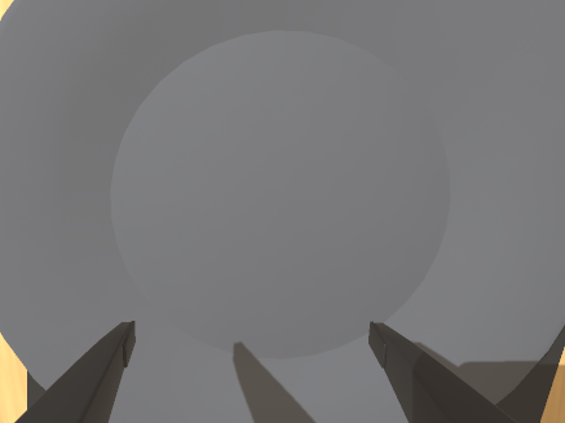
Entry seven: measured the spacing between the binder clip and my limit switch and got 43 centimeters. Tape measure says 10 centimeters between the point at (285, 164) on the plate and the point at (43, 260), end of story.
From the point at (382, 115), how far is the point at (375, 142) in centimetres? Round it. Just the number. 1
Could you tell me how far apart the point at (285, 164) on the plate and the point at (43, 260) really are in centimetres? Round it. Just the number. 10
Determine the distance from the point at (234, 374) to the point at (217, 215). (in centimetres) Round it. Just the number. 7
